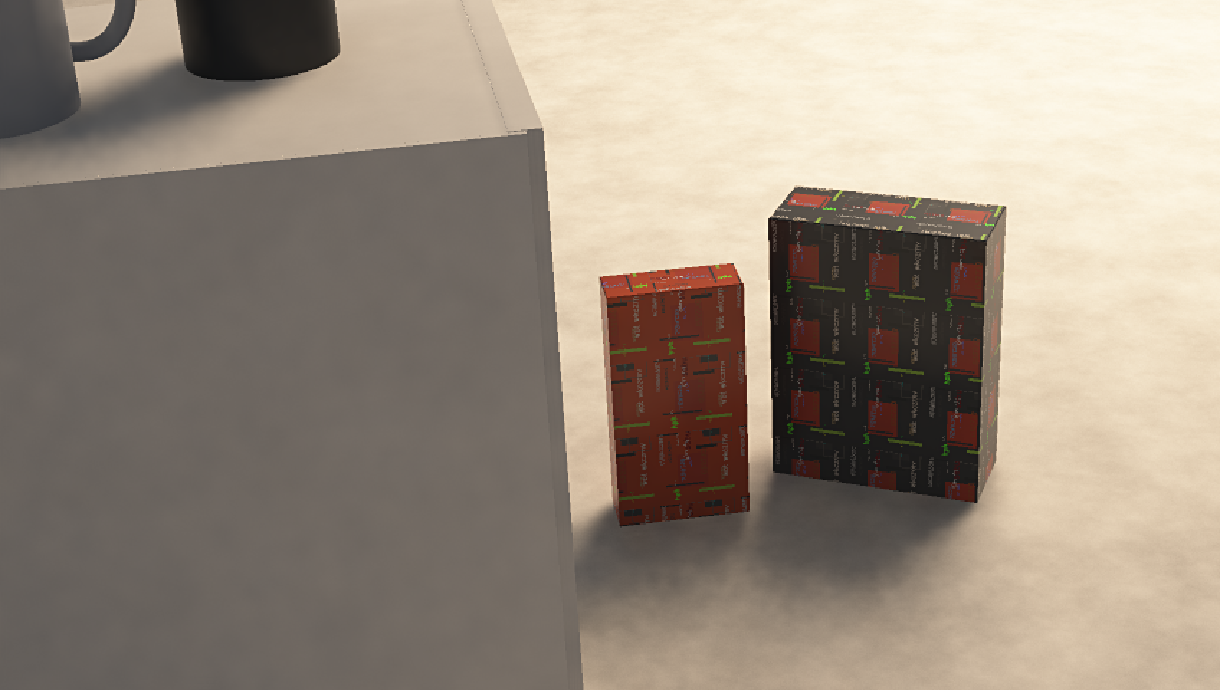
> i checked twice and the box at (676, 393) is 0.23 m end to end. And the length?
0.23 m
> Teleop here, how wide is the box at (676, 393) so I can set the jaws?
roughly 0.12 m
